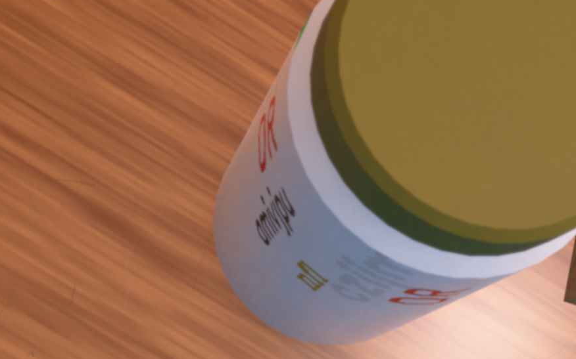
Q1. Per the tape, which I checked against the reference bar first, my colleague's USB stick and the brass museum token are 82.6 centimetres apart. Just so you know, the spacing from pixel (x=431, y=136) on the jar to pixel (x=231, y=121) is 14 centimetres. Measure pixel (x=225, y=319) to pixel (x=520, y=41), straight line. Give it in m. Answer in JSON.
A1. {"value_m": 0.14}

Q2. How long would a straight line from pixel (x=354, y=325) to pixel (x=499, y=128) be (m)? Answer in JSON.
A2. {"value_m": 0.09}

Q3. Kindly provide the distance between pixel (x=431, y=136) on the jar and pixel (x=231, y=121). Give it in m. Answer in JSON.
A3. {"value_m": 0.14}

